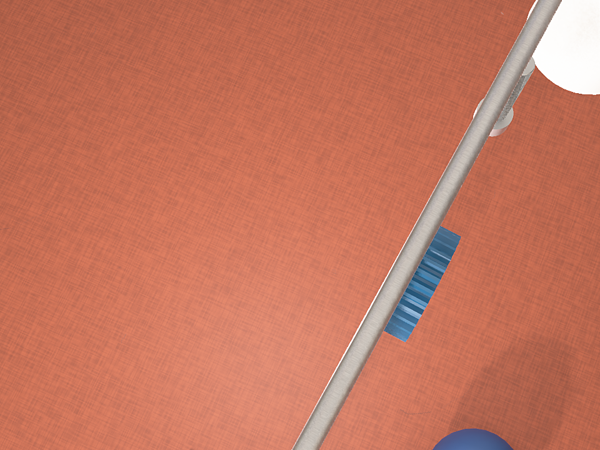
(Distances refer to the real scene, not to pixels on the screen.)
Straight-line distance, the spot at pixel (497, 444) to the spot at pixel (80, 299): 35 cm.
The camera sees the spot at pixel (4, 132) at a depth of 82 cm.
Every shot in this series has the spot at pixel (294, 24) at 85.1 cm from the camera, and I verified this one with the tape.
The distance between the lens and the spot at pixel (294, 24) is 85.1 cm.
